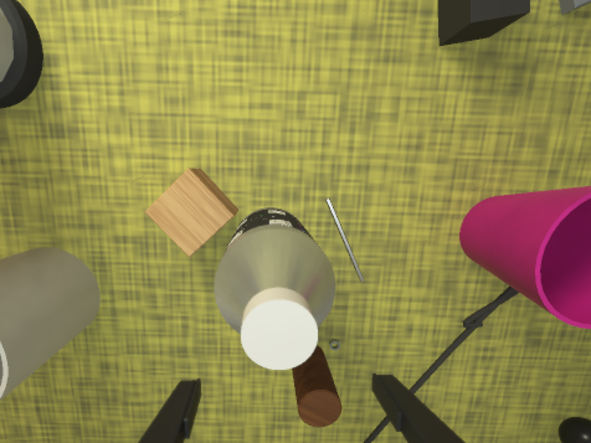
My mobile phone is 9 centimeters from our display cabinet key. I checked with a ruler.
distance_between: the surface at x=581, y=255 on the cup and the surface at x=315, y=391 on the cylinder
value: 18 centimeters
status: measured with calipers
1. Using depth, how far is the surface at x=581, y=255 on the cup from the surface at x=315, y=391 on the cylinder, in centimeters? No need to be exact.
18 centimeters
